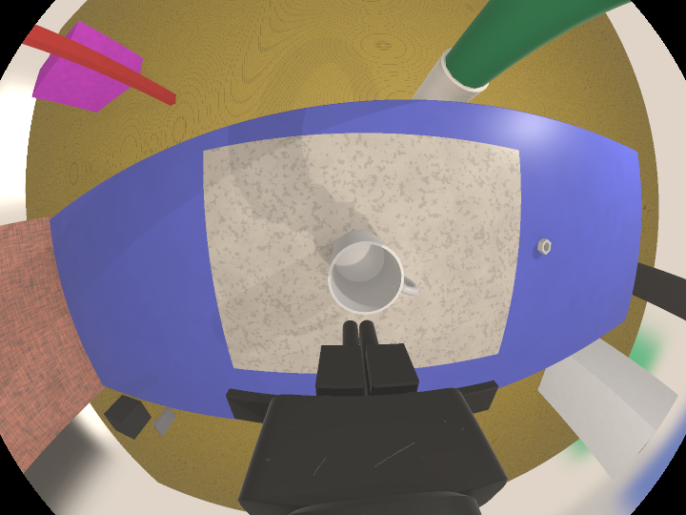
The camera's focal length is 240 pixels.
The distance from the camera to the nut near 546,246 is 13 inches.
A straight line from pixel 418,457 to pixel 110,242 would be 24 inches long.
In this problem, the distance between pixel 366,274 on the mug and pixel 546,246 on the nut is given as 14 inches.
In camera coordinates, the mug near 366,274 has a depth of 14 inches.
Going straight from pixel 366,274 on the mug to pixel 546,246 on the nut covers 14 inches.
